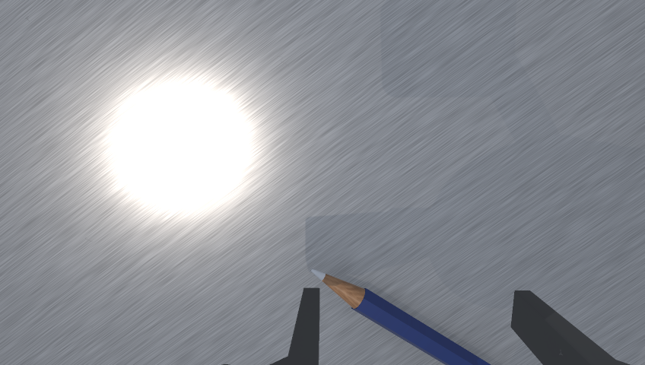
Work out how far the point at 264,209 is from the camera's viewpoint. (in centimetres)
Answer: 16.2cm.
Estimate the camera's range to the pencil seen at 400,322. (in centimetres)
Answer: 16.4cm.
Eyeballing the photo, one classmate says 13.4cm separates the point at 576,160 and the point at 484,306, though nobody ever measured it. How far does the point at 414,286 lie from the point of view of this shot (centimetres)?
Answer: 17.2cm.
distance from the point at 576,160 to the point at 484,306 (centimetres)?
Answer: 7.1cm.
